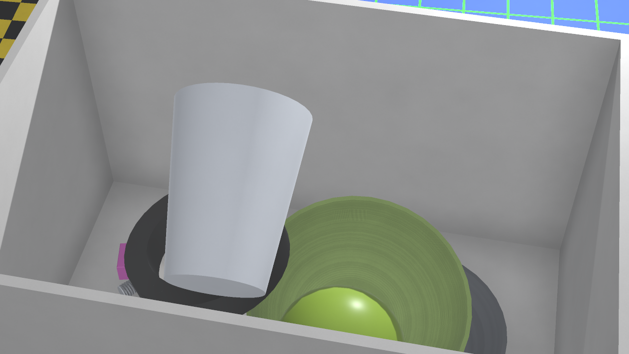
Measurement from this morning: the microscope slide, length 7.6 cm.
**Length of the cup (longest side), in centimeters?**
Roughly 12.8 cm

